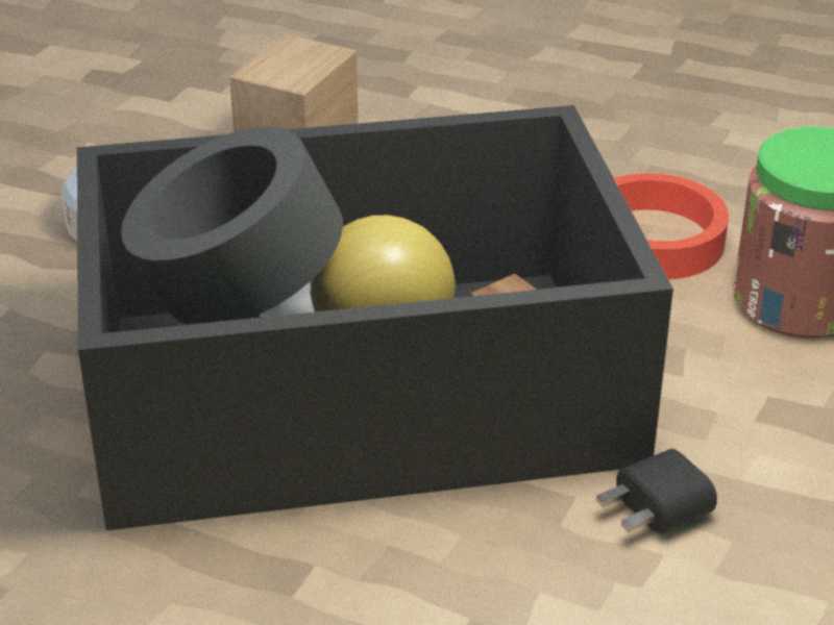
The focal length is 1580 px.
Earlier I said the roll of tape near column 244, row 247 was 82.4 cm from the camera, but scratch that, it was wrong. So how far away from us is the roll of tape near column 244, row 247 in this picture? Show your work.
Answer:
Actual span ≈ 10.5 cm
Opposite edges: (147, 279), (320, 176)
Span in the image = √((320 - 147)² + (279 - 176)²) = 201 px
Distance = focal length · actual span / span in the image = 1580 · 10.5 / 201 = 82.5 cm
